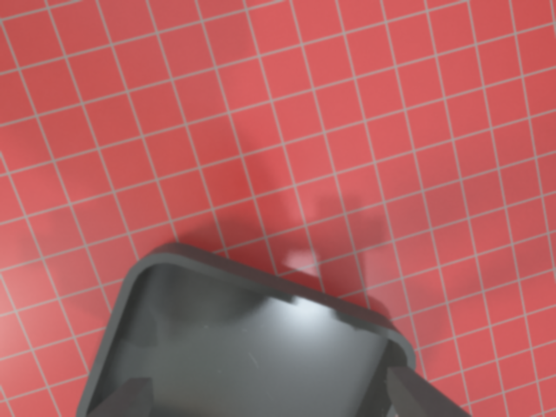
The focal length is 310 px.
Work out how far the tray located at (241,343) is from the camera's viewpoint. Close to 11.2 cm.
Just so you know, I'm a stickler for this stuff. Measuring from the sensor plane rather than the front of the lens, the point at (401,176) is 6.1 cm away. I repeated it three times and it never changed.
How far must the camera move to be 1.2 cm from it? Going by the figure you gave, it's 4.9 cm.
